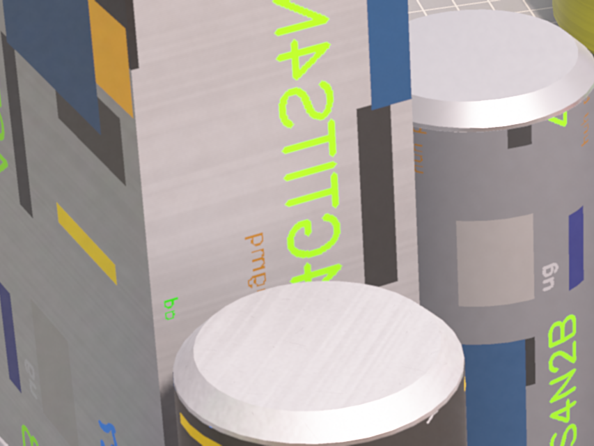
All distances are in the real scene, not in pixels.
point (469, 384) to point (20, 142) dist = 4.5 inches
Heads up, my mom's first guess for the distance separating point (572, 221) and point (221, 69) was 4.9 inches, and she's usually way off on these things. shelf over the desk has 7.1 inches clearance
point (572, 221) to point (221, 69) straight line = 4.7 inches
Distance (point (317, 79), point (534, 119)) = 3 inches
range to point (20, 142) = 24.1 inches
